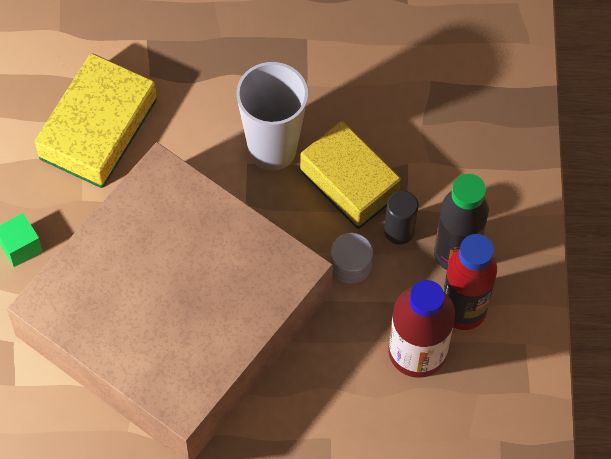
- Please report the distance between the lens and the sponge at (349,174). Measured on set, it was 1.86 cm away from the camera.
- It looks closer to 1.86 meters, so I'd double-check that 1.86 cm.
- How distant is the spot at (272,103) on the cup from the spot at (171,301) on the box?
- Around 0.24 meters.
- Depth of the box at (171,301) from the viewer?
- Around 1.77 meters.
